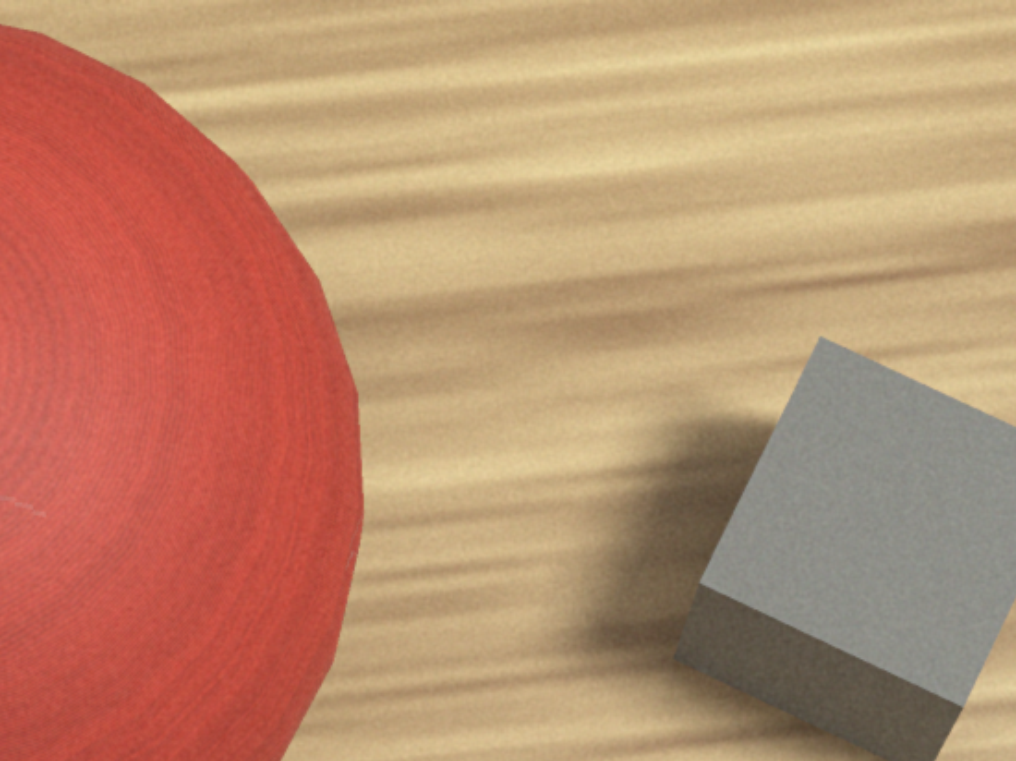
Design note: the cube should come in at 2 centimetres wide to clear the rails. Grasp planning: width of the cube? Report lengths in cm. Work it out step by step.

Distance from the camera ≈ 53.7 cm
Edge pixels: (743, 494), (1003, 618)
Apparent size = √((1003 - 743)² + (618 - 494)²) = 288 px
Focal length ≈ 5950 px
Actual size = distance from the camera × apparent size / focal length = 53.7 × 288 / 5950 = 2.6 cm
